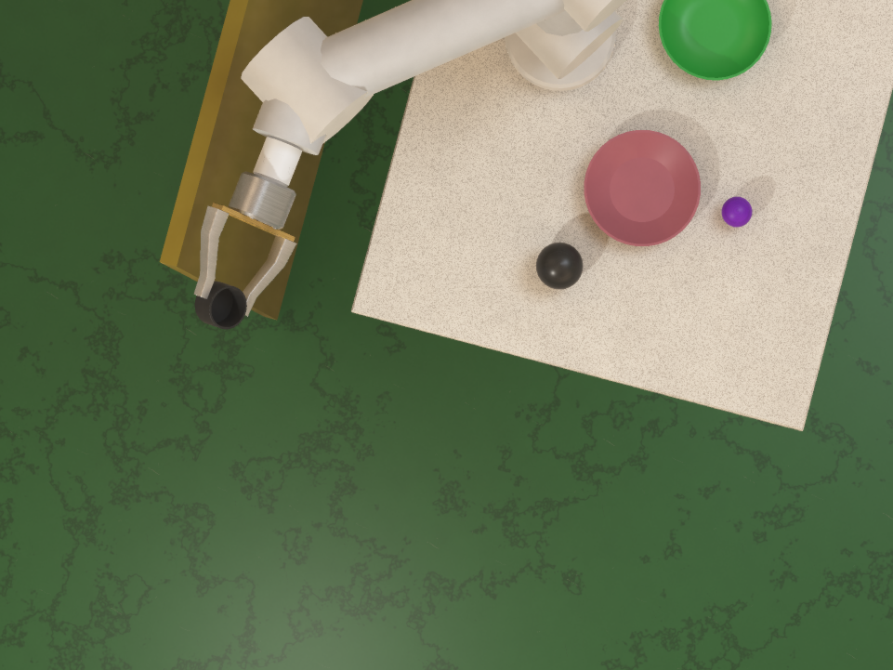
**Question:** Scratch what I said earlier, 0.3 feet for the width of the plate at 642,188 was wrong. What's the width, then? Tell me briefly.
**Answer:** For the plate at 642,188, the width is 0.5 feet.

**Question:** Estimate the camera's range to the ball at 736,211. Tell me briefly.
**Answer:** Relative to the camera, the ball at 736,211 sits at a depth of 12.6 feet.

